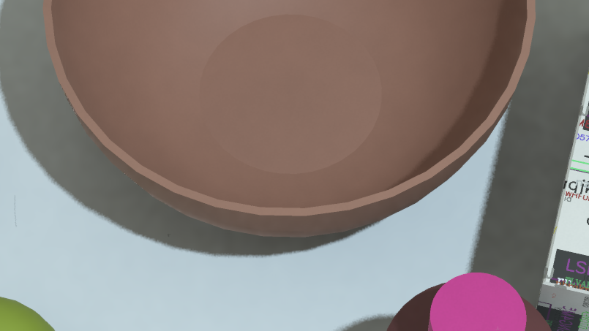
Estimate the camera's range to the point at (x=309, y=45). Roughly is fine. 87 cm.
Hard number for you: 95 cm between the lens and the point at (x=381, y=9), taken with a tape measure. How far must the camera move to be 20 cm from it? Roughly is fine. 75 cm.
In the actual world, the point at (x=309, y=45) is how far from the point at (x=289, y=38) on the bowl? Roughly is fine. 1 cm.
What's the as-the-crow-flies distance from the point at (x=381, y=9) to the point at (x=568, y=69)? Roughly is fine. 8 cm.
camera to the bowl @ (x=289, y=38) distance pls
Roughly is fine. 95 cm.
